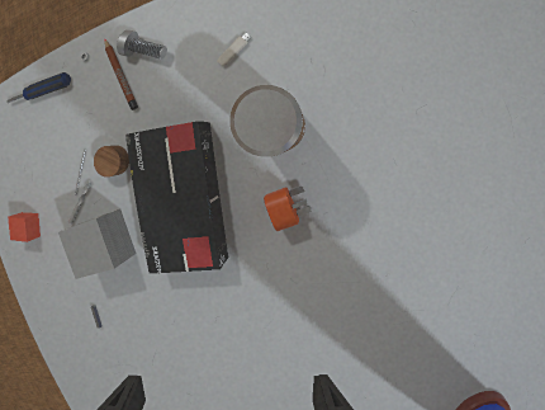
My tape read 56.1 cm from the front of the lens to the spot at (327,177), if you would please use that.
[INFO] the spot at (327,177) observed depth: 56.1 cm
